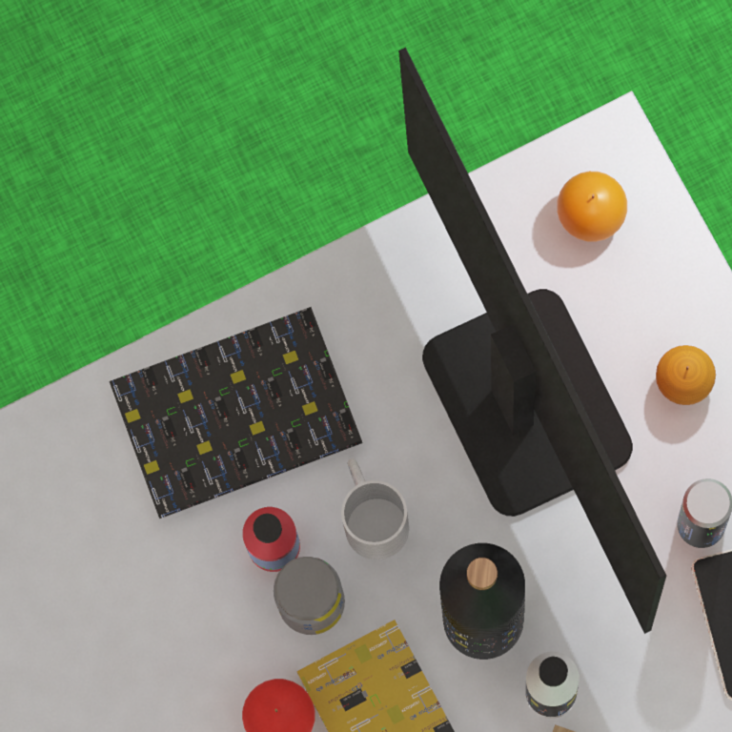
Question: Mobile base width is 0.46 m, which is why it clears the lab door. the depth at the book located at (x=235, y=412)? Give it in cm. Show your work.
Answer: True size: about 23.5 cm
Endpoints: (134, 449), (336, 375)
Size in pixels = sqrt((336 - 134)^2 + (449 - 375)^2) = 215 px
Focal length: about 3540 px
Distance = focal length * true size / size in pixels = 3540 * 23.5 / 215 = 386.9 cm
